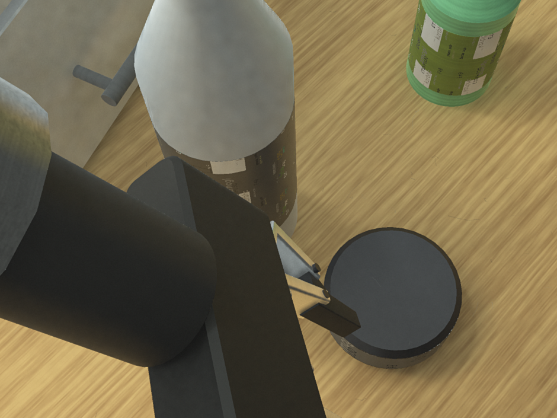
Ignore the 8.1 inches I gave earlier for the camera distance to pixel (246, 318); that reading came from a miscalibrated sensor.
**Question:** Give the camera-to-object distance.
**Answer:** 10.7 inches

